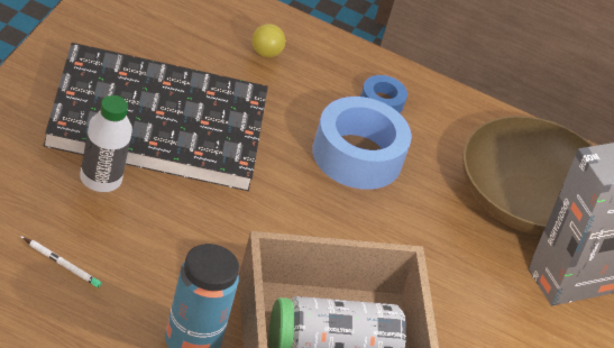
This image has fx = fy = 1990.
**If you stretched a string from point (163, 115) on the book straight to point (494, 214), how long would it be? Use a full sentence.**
The Euclidean distance from point (163, 115) on the book to point (494, 214) measures 0.42 metres.

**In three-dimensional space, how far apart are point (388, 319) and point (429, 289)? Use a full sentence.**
In the real scene, point (388, 319) and point (429, 289) are separated by 0.07 metres, point to point.

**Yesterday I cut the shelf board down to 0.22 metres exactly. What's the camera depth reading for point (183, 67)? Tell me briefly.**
The camera is separated from point (183, 67) by 2.47 metres.

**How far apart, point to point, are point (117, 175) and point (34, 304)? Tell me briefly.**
Straight-line distance, point (117, 175) to point (34, 304): 0.21 metres.

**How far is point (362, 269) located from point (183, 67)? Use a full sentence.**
The vector from point (362, 269) to point (183, 67) has a length of 0.38 metres.

